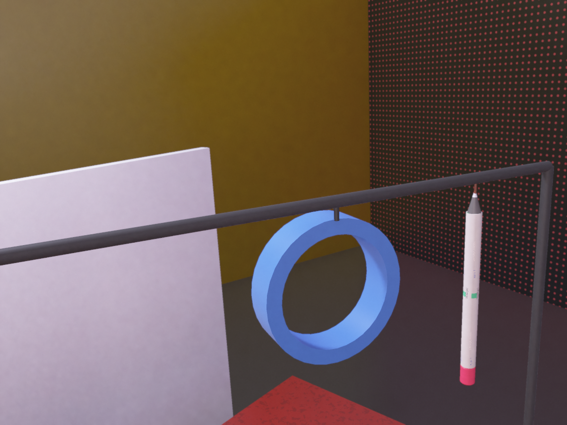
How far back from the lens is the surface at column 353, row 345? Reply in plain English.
Maybe 34 centimeters.
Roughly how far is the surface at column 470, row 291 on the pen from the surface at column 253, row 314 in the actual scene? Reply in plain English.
About 288 centimeters, straight-line.
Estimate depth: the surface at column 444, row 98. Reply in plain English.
Maybe 348 centimeters.
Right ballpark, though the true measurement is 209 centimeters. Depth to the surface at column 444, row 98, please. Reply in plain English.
That's given as 209 centimeters.
